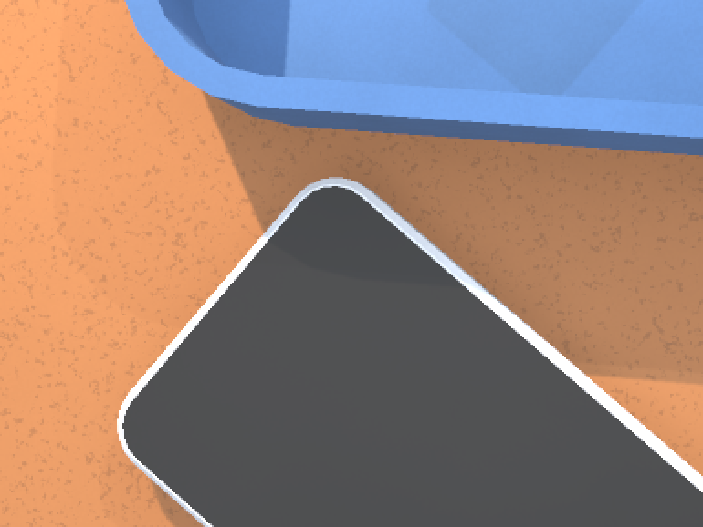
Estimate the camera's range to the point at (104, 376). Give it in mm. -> 202 mm
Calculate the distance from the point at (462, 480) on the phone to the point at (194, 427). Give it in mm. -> 58 mm
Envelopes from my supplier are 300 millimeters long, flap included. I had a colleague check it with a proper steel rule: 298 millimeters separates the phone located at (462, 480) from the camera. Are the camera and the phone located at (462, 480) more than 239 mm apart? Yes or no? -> yes
